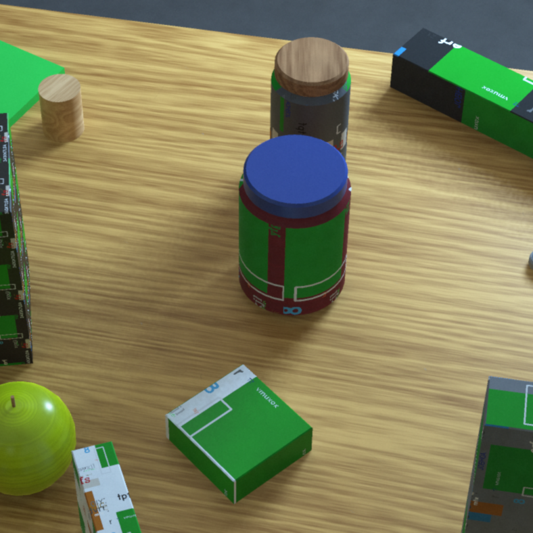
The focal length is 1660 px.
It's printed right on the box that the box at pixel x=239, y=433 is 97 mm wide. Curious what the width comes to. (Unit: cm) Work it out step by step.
Physical span ≈ 9.7 cm, as given
There's nothing to calculate: the width is 9.7 cm.
